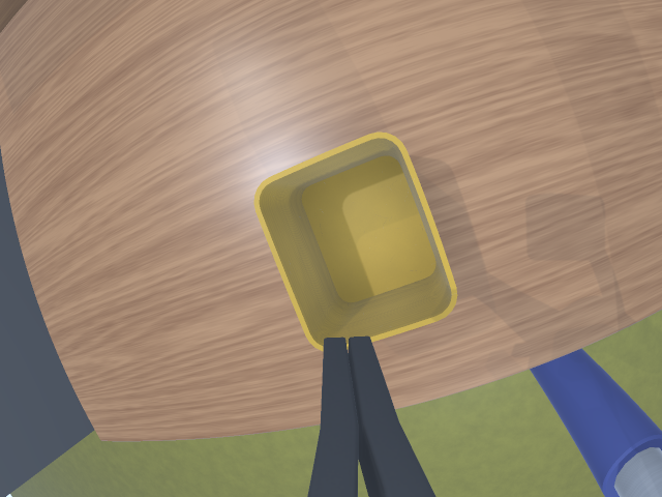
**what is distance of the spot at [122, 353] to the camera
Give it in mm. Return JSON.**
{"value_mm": 341}

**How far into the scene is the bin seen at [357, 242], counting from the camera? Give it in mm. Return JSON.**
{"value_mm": 273}

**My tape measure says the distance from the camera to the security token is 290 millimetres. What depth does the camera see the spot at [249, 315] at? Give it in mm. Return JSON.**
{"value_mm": 302}

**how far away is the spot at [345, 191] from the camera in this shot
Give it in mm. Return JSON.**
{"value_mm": 269}

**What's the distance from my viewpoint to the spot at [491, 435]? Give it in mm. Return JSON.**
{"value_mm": 1135}

